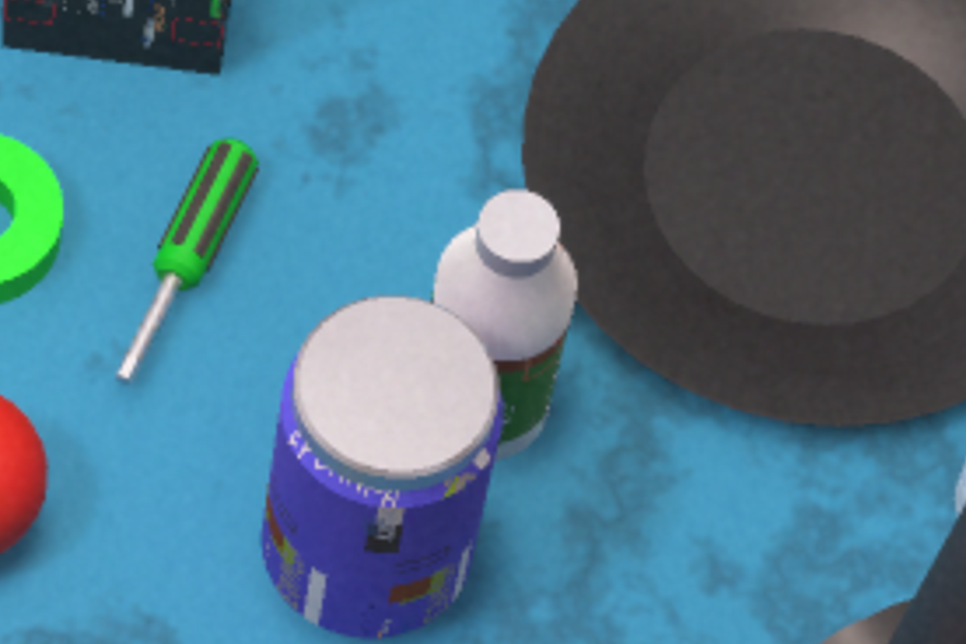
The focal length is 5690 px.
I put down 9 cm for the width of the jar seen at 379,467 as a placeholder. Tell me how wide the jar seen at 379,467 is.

~8 cm

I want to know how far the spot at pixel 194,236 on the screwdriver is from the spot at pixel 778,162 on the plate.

~24 cm

